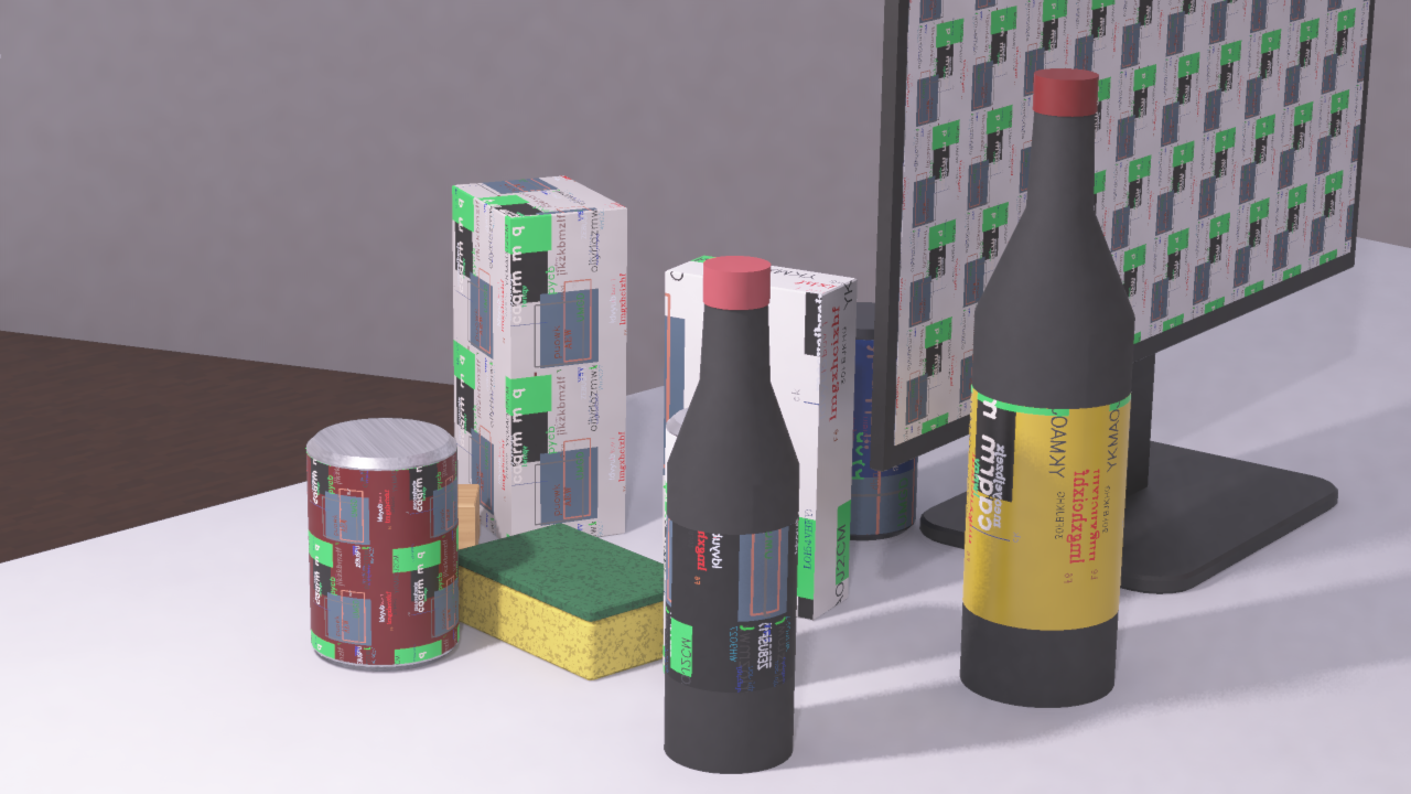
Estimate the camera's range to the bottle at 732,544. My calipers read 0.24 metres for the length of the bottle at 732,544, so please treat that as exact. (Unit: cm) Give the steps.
Actual span ~ 24.0 cm, as given
Endpoints: (727, 773), (737, 256)
Span in pixels = sqrt((737 - 727)**2 + (773 - 256)**2) = 517 px
Focal length ~ 3030 px
Distance = focal length * actual span / span in pixels = 3030 * 24.0 / 517 = 140.7 cm
